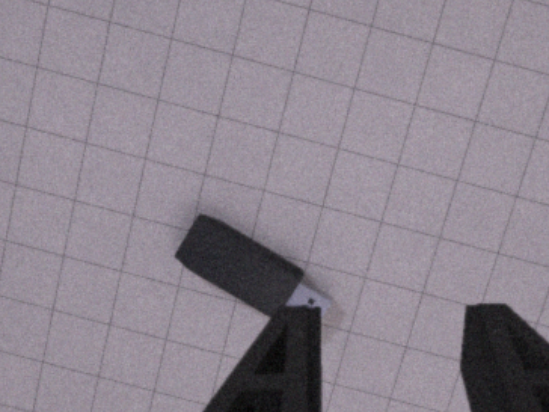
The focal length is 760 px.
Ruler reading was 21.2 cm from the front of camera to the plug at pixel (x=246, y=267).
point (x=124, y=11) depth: 20.6 cm
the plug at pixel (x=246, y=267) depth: 21.2 cm
